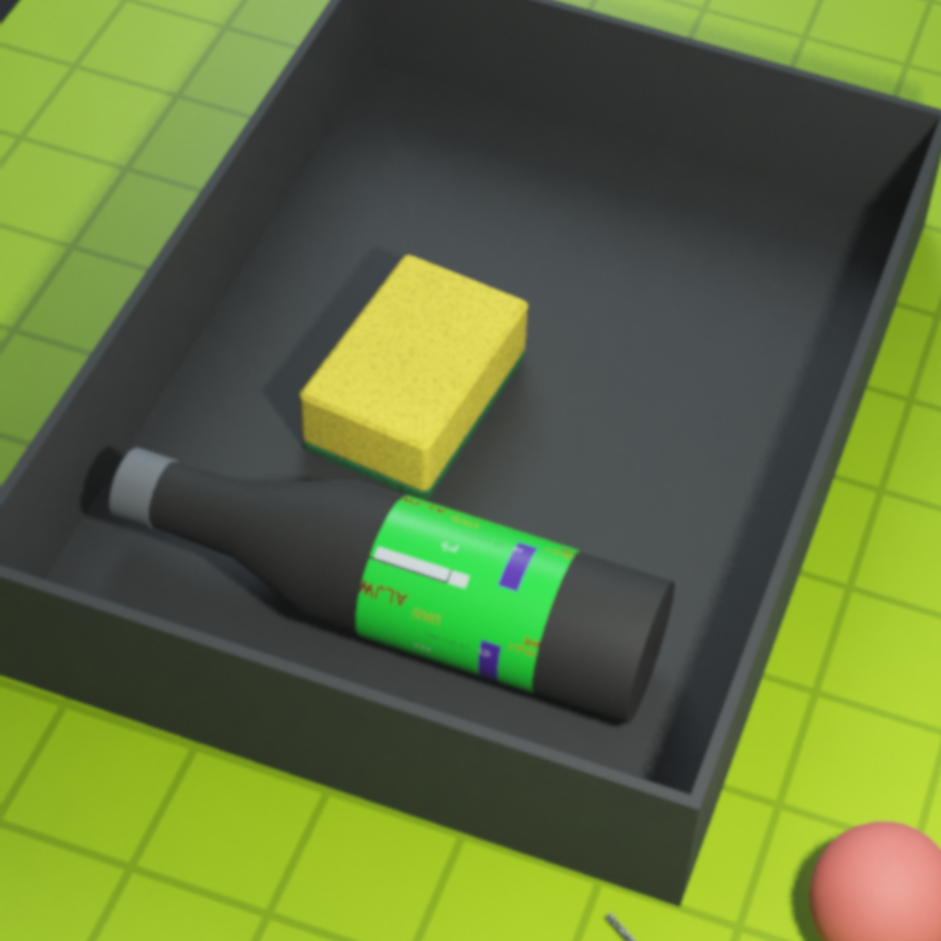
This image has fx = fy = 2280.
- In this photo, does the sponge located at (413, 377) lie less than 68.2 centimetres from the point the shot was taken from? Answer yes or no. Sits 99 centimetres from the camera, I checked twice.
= No
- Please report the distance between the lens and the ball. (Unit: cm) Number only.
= 83.2
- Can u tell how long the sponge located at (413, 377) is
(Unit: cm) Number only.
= 10.2
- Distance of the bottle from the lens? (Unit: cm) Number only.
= 90.1
